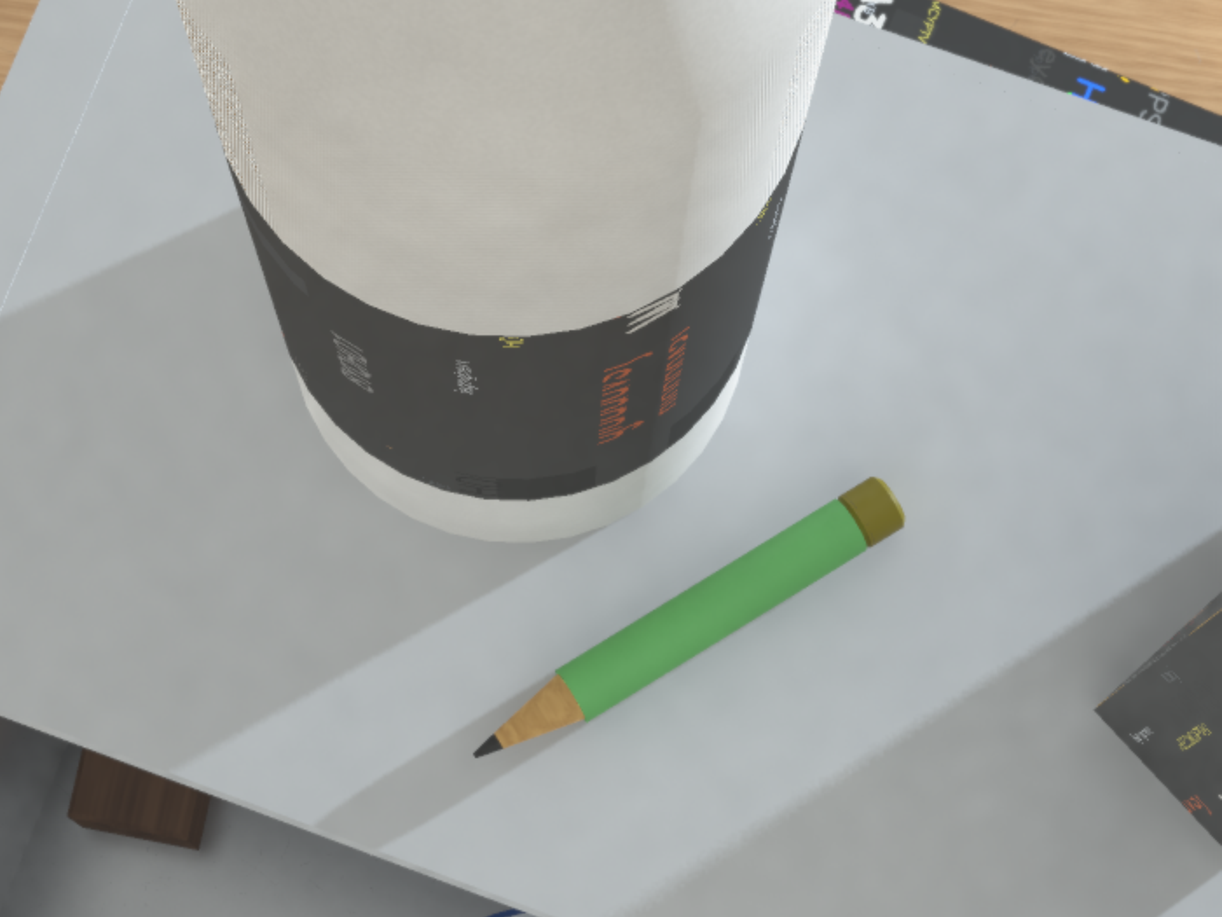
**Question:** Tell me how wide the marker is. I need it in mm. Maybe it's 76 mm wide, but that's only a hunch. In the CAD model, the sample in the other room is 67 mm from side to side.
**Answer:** The width across the marker works out to 11 mm.

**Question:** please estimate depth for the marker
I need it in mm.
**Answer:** The depth of the marker is 571 mm.

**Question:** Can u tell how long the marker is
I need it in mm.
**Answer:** The span of the marker along its longest direction is 92 mm.

